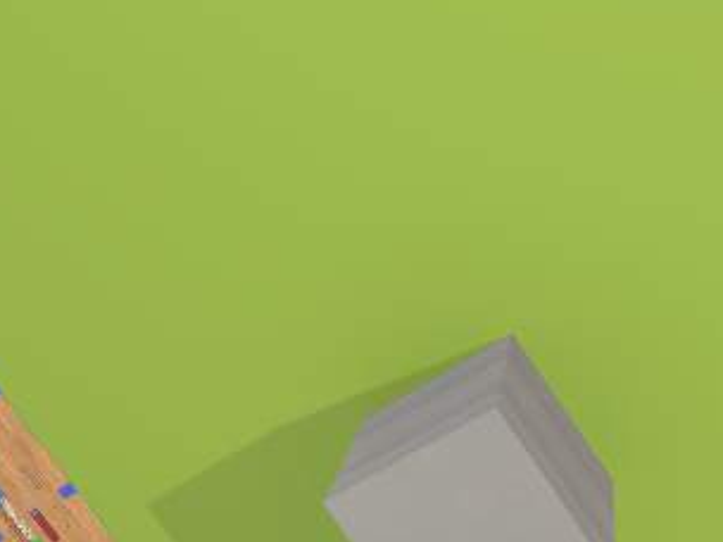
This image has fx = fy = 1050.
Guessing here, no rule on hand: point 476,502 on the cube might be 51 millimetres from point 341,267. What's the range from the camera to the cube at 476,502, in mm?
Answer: 191
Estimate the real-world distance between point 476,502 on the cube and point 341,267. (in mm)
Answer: 60
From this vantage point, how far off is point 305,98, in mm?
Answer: 216
